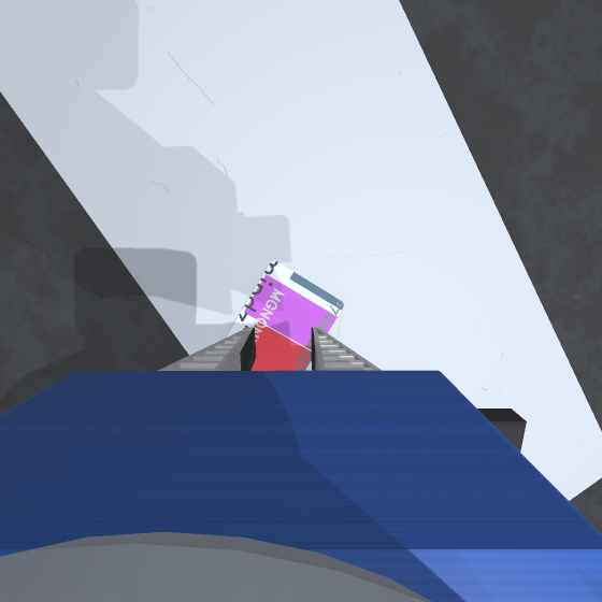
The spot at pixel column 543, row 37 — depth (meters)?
0.184
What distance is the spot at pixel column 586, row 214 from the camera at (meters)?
0.201
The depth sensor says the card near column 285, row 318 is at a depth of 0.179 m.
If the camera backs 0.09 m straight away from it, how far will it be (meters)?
0.269
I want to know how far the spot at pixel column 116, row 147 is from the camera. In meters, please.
0.158
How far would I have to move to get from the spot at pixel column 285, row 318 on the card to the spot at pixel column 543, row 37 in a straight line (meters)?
0.245
